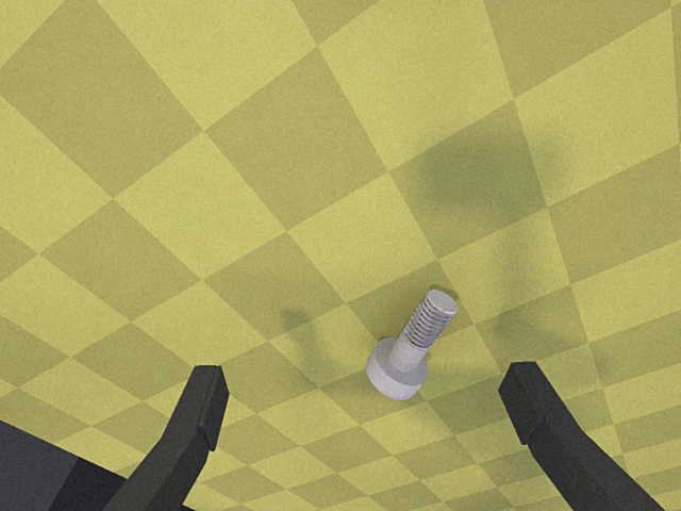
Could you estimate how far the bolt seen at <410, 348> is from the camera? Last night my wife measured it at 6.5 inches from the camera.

6.5 inches

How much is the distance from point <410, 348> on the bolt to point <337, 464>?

6.5 inches

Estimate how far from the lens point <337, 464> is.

10.7 inches

